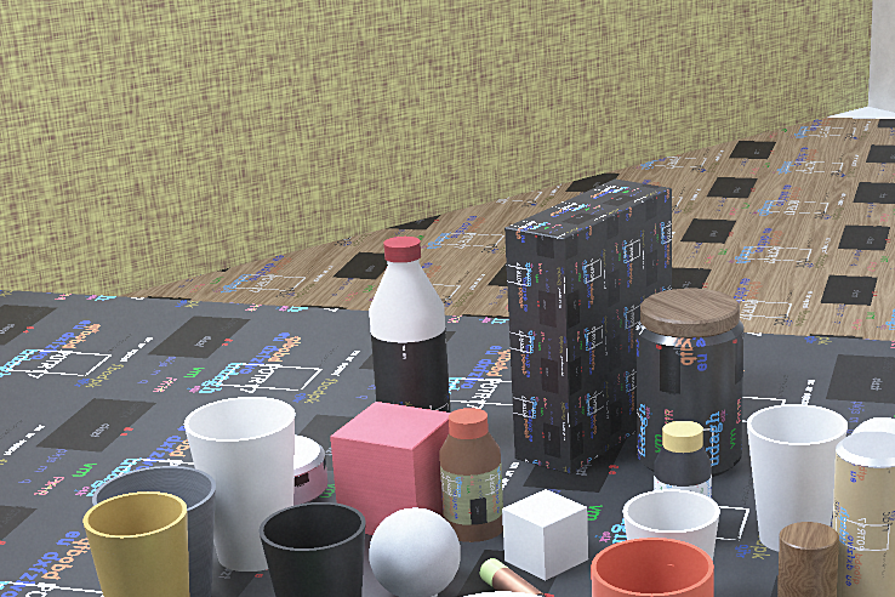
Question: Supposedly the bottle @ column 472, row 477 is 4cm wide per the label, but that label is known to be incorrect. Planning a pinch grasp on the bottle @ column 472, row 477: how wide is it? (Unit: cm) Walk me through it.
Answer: Distance ≈ 135.4 cm
Opposite edges: (440, 476), (501, 473)
Apparent size = √((501 - 440)² + (476 - 473)²) = 61 px
Focal length ≈ 1760 px
Actual size = distance · apparent size / focal length = 135.4 · 61 / 1760 = 4.7 cm
